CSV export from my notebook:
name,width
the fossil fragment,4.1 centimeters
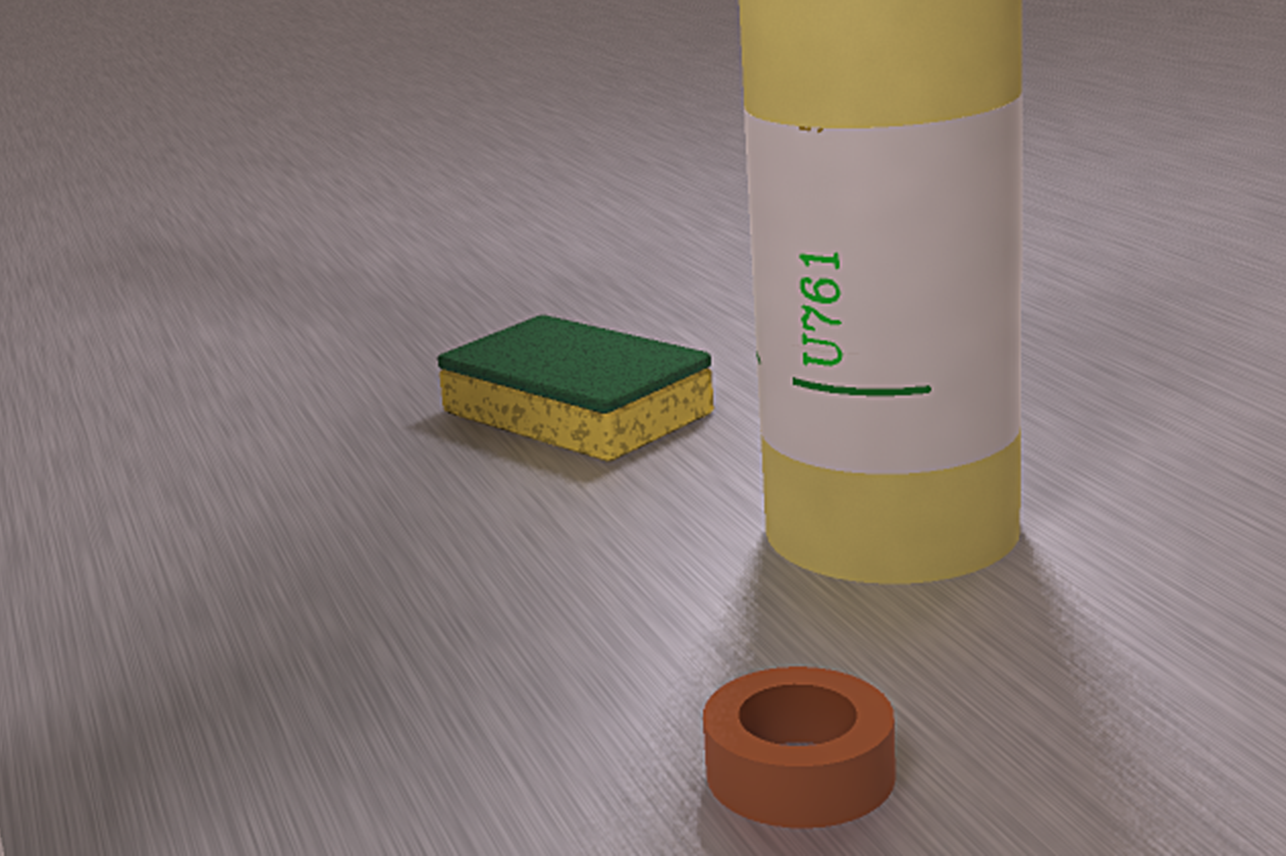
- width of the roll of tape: 4.9 centimeters
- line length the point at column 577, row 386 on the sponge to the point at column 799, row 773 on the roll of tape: 27.8 centimeters
